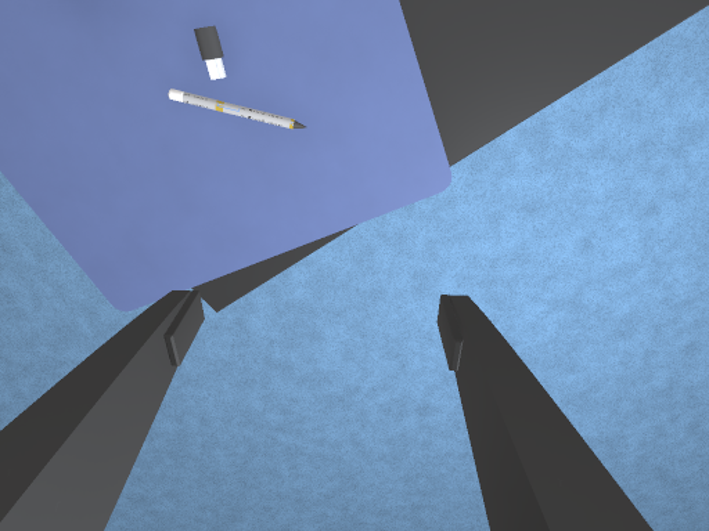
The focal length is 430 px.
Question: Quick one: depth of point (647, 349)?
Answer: Approx. 1500 mm.

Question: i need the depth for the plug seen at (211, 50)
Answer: Approx. 346 mm.

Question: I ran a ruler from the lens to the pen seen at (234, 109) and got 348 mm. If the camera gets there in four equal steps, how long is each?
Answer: 87 mm.

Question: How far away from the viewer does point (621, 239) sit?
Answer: Approx. 1201 mm.

